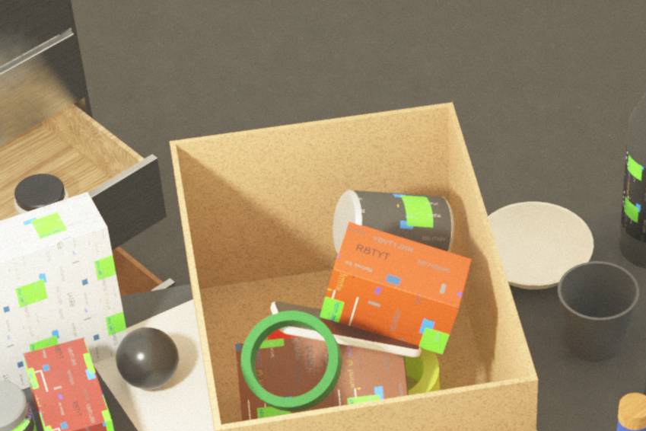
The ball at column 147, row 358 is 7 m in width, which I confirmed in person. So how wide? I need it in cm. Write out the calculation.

7 m can't be right, so I'll go by the picture.
Depth ≈ 209.3 cm
Edge pixels: (116, 358), (178, 358)
Size in pixels = 178 - 116 = 62 px
Focal length ≈ 1990 px
True size = depth * size in pixels / focal length = 209.3 * 62 / 1990 = 6.5 cm
